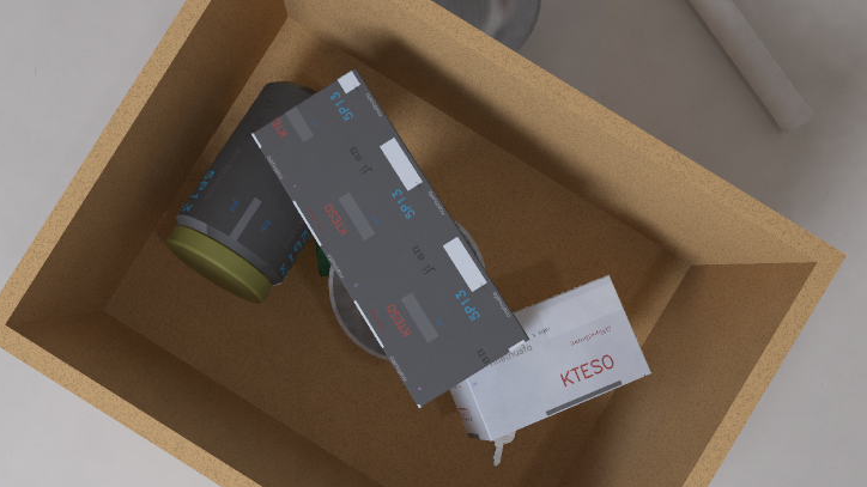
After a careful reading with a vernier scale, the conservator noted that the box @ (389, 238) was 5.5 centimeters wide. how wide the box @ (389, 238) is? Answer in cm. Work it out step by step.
True size ≈ 5.5 cm (your figure)
Answer: 5.5 cm
